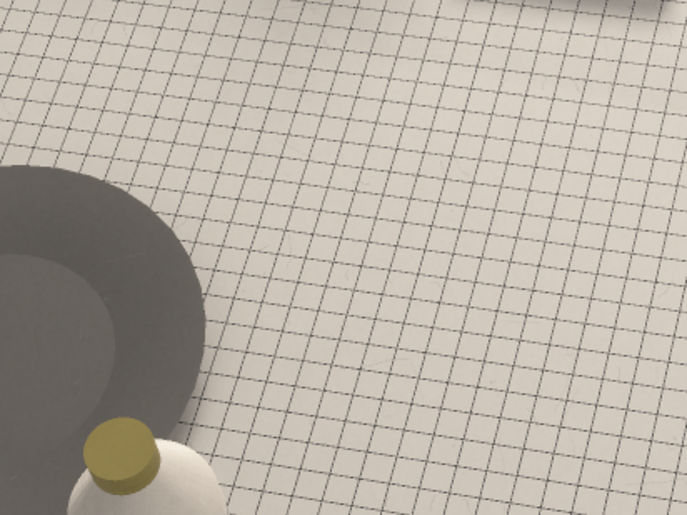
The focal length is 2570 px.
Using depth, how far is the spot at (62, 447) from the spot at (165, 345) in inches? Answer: 2.8
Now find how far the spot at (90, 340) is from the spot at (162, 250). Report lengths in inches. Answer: 2.3
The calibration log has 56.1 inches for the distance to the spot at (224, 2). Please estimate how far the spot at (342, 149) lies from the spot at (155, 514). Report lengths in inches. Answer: 12.8
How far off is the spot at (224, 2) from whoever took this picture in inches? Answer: 56.1
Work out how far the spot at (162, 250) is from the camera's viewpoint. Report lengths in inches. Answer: 51.9
